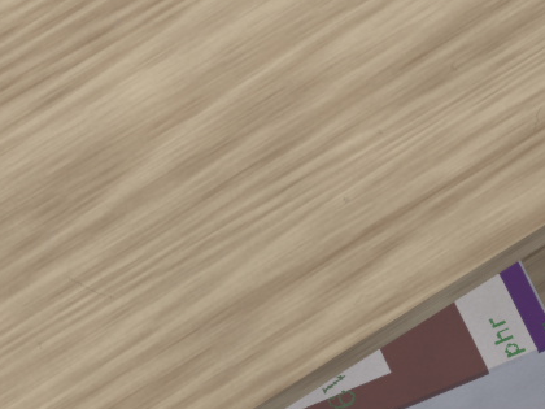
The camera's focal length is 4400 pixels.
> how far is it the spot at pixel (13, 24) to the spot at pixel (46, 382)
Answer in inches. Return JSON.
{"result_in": 3}
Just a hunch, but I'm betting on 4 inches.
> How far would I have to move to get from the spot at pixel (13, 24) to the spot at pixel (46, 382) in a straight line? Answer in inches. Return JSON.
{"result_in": 3}
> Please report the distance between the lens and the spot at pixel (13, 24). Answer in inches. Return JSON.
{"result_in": 33.6}
